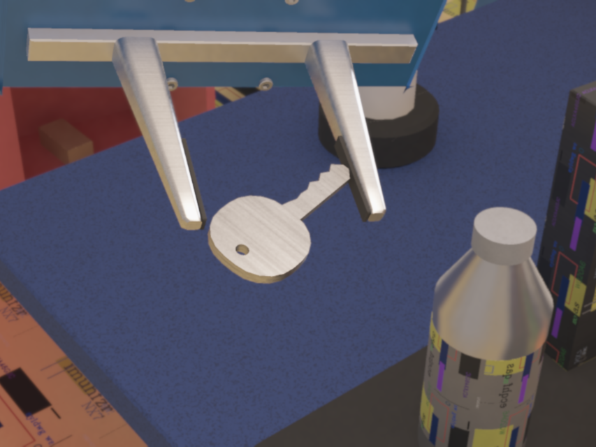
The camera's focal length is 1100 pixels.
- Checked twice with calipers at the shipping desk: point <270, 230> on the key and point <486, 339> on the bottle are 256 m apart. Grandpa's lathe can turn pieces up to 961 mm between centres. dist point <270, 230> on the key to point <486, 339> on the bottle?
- It looks closer to 256 mm, so I'd double-check that 256 m.
